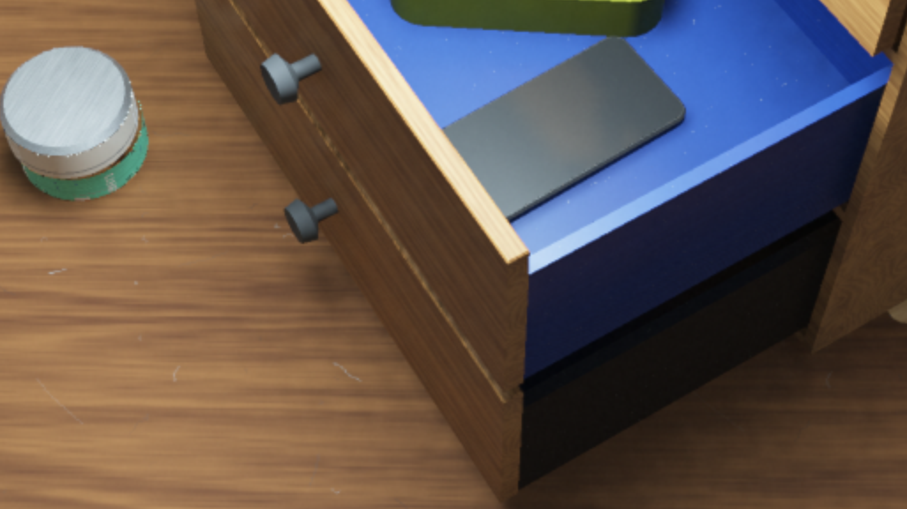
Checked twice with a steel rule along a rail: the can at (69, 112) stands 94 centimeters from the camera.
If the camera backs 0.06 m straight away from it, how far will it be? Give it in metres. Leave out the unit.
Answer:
1
